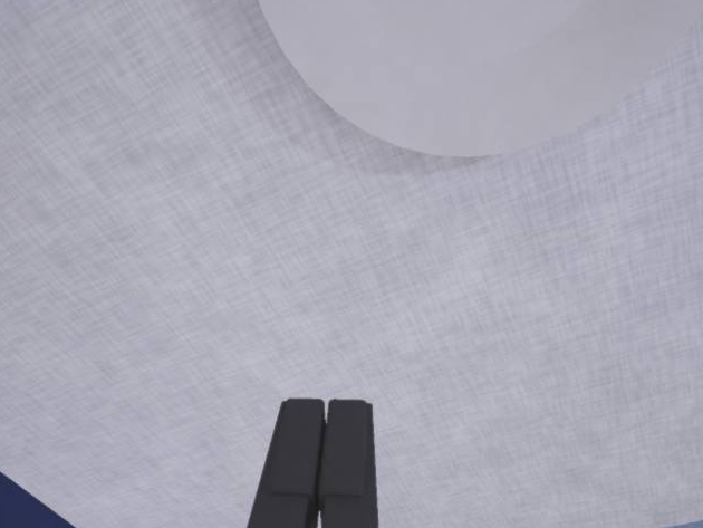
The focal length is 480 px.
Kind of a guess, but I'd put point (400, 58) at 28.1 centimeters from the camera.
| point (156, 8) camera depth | 27.1 centimeters |
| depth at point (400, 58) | 27.6 centimeters |
